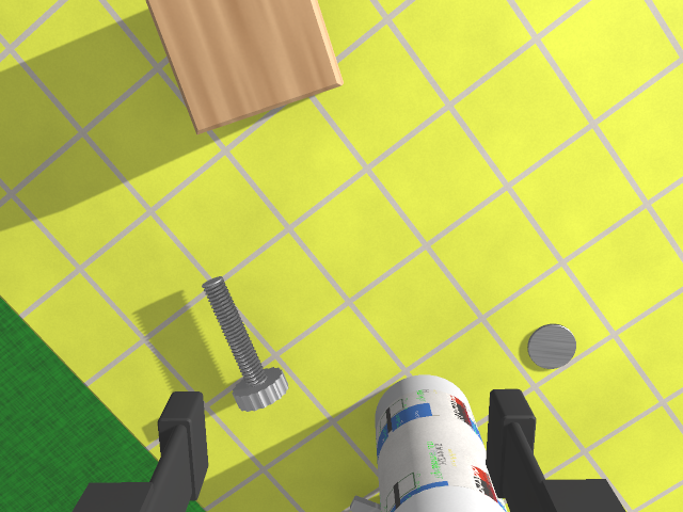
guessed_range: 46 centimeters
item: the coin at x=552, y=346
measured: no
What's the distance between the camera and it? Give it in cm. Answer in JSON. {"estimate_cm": 29.9}
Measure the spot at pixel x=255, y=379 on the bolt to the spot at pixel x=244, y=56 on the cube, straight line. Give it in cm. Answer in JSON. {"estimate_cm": 13.9}
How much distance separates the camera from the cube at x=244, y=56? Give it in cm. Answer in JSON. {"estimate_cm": 21.9}
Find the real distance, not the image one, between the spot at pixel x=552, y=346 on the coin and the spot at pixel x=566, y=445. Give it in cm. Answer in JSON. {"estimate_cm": 5.3}
